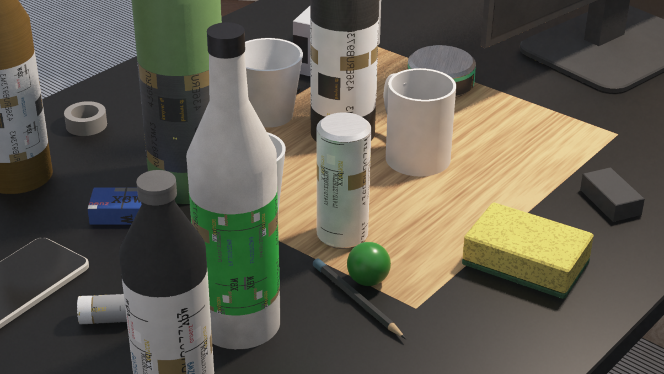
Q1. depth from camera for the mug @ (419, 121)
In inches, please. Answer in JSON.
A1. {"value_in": 49.9}

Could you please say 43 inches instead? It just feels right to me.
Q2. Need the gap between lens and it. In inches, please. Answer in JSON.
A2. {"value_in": 49.9}

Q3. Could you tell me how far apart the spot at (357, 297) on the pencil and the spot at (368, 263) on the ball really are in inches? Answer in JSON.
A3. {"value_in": 1.3}

